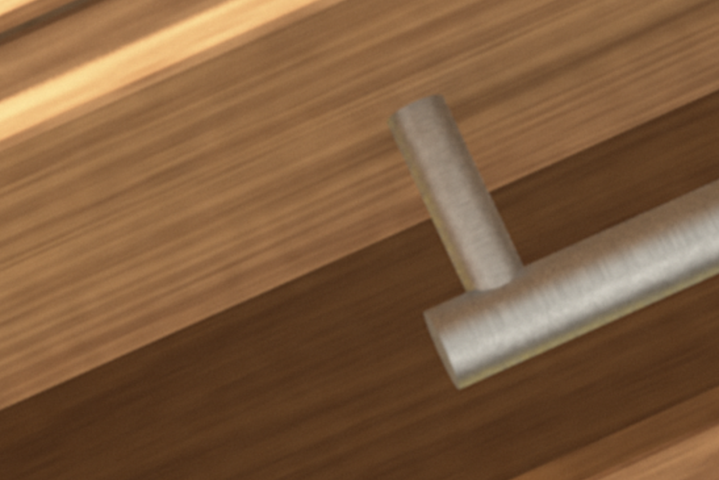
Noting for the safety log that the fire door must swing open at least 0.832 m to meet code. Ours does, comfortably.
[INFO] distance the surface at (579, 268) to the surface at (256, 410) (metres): 0.232
